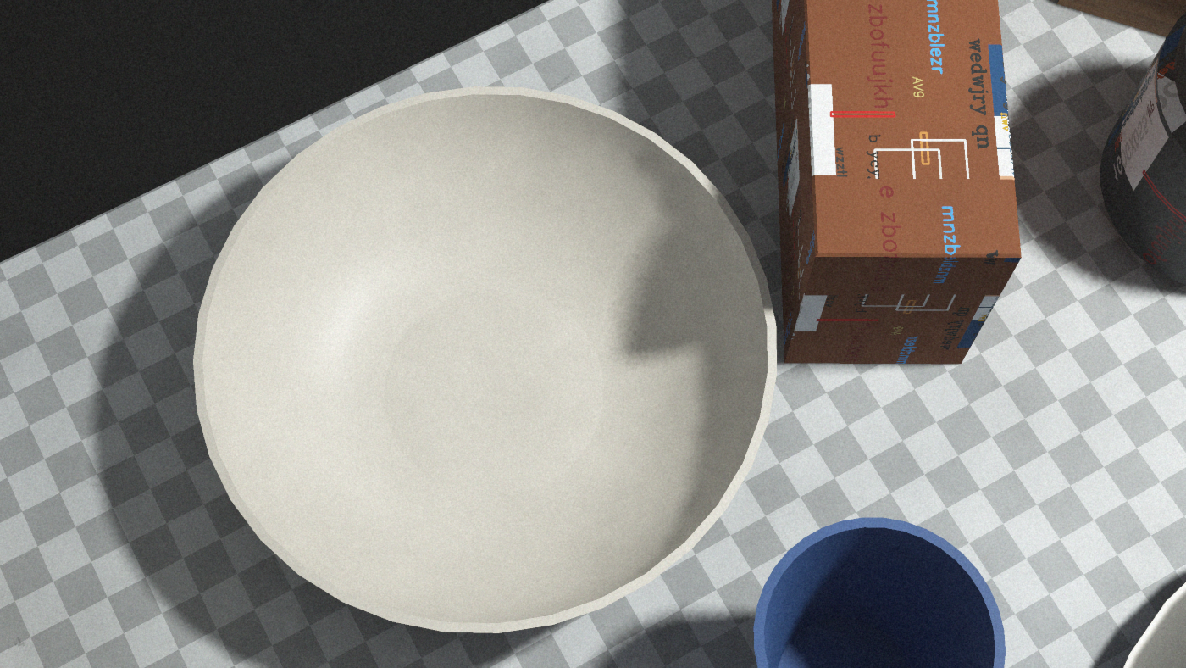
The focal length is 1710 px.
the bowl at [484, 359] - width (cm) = 19
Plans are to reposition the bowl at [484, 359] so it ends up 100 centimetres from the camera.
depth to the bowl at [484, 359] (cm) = 60
